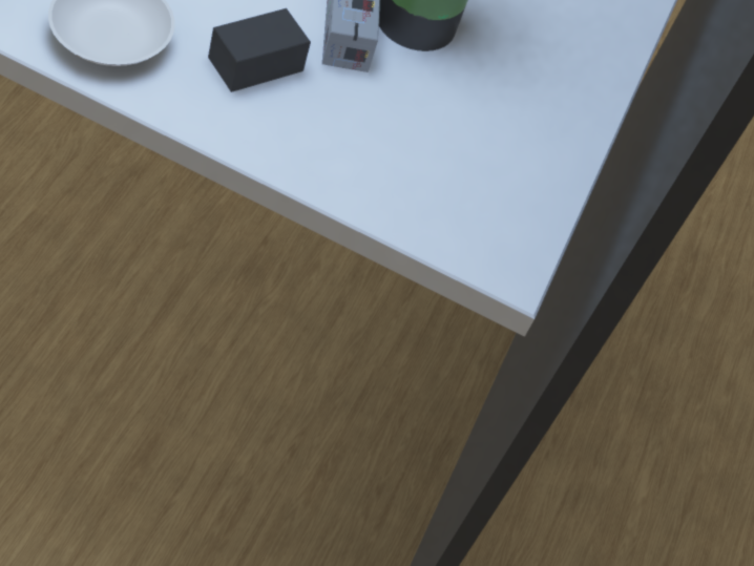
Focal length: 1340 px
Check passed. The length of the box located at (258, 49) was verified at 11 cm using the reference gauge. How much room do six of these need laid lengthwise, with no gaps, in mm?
660 millimetres
